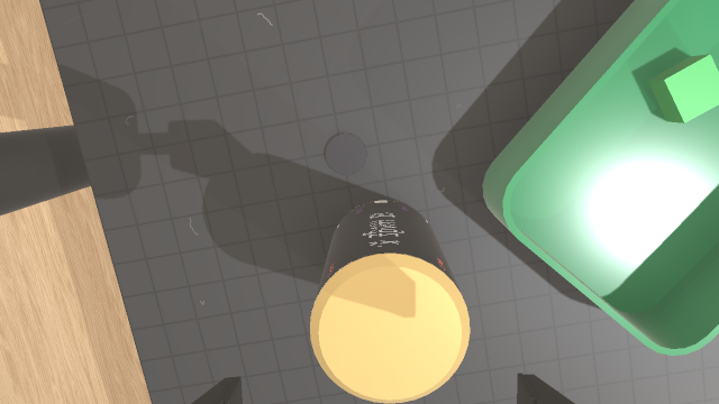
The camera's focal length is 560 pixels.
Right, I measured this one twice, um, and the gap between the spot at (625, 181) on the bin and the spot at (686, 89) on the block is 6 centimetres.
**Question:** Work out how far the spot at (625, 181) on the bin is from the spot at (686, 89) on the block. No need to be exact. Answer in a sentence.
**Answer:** The spot at (625, 181) on the bin and the spot at (686, 89) on the block are 6 centimetres apart.

